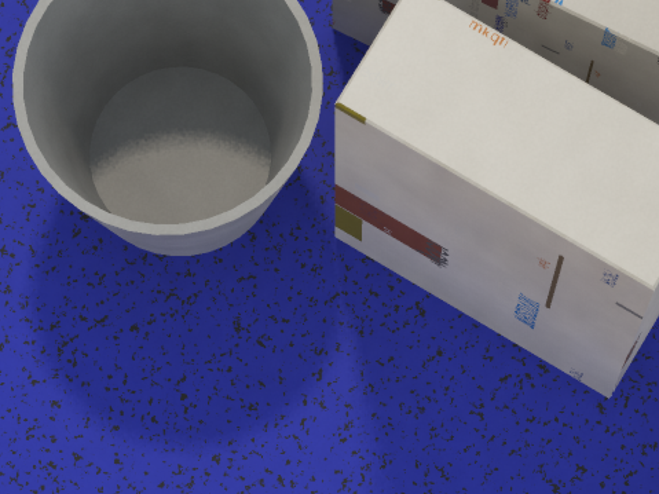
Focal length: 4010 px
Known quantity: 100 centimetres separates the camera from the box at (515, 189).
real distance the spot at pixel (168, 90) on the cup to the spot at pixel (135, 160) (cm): 2.3
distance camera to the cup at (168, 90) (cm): 117.5
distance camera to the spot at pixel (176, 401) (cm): 116.1
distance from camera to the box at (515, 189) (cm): 100
